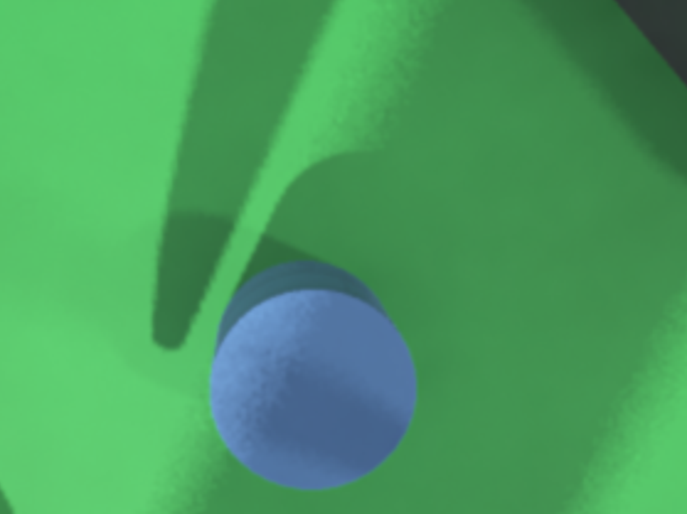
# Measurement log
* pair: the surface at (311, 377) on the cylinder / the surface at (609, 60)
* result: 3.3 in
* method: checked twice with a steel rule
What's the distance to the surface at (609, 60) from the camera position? about 6.5 in
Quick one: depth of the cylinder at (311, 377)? about 5.8 in
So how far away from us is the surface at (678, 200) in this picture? about 6.8 in
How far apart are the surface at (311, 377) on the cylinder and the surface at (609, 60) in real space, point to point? 3.3 in
